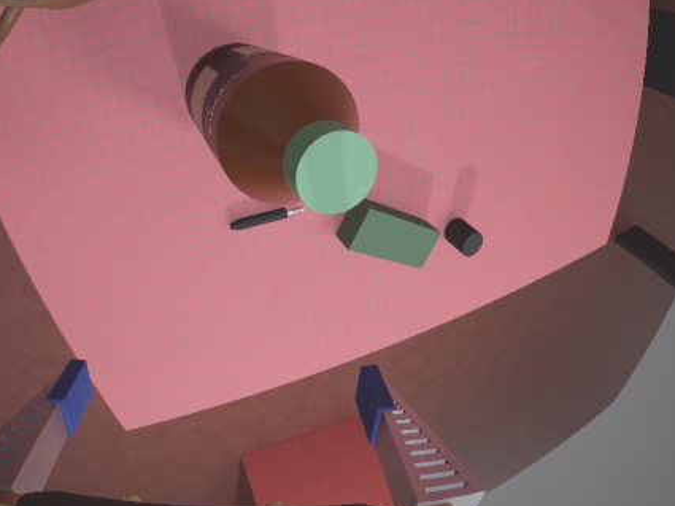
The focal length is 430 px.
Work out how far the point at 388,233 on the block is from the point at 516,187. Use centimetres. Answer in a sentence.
It comes to 17.5 cm.

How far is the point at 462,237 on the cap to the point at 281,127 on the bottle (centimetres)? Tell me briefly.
Approximately 26.7 cm.

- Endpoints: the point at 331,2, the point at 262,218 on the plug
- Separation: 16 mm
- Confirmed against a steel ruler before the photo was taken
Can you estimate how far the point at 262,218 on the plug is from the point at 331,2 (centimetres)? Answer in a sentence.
About 15.5 cm, going by the photo. Is 16 mm a typo?

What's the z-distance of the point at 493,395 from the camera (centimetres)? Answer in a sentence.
The camera is 242.3 cm from the point at 493,395.

